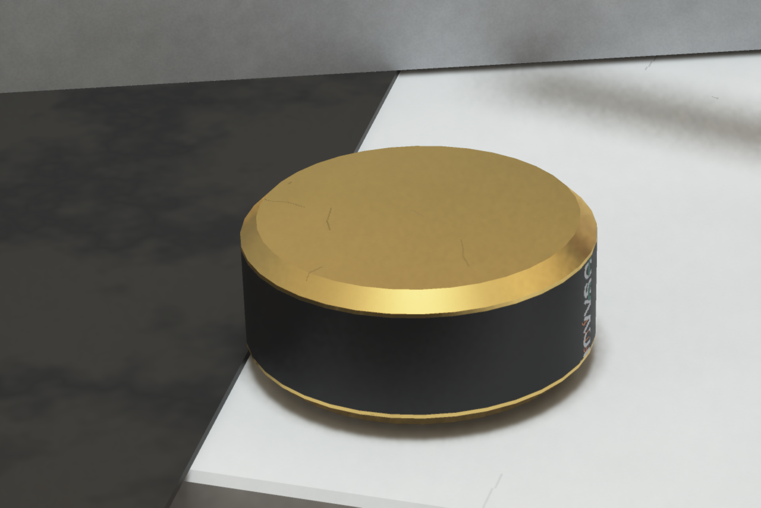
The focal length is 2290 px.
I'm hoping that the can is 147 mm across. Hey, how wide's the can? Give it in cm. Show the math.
Distance: about 53.6 cm
Opposite edges: (243, 284), (596, 284)
Span in pixels = 596 - 243 = 353 px
Physical span = distance * span in pixels / focal length = 53.6 * 353 / 2290 = 8.3 cm
